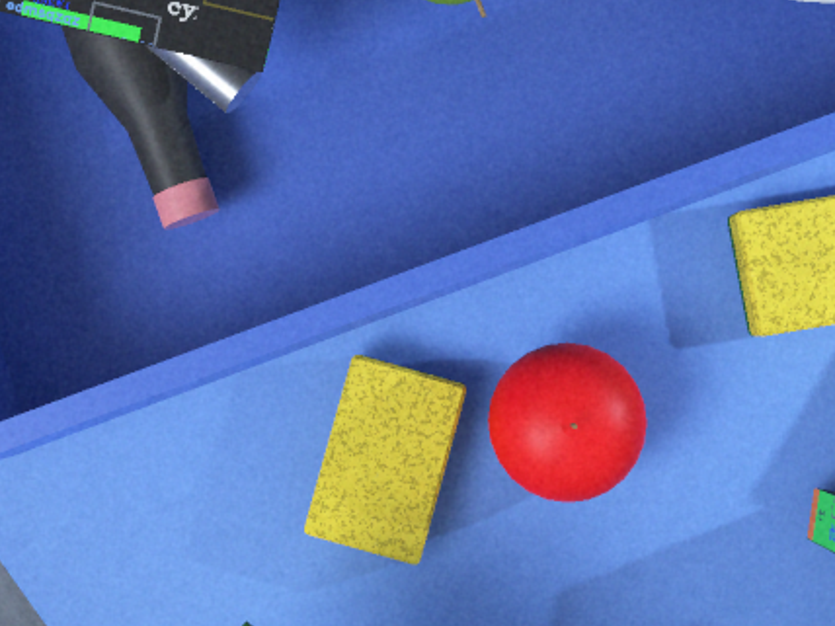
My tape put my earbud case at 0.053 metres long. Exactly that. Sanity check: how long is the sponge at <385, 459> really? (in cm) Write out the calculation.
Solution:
Distance ≈ 80.0 cm
Edges: (361, 548), (410, 369)
Size in pixels = sqrt((410 - 361)^2 + (548 - 369)^2) = 186 px
Focal length ≈ 1570 px
Physical size = distance * size in pixels / focal length = 80.0 * 186 / 1570 = 9.5 cm
